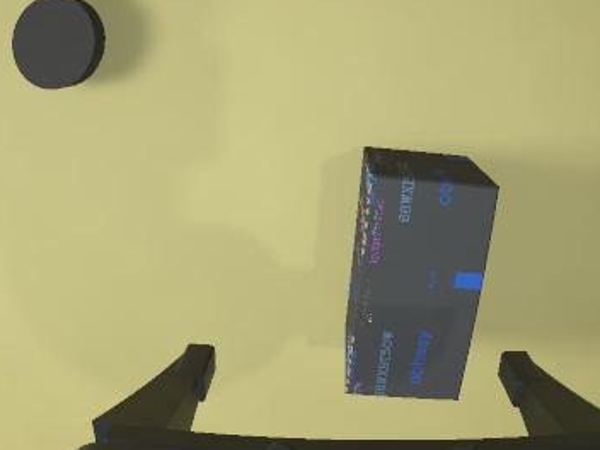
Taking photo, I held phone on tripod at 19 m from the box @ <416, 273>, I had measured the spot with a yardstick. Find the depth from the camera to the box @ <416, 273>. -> That 19 m doesn't fit this picture. I'd estimate 0.189 m.
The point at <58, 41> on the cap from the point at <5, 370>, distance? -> It comes to 0.174 m.
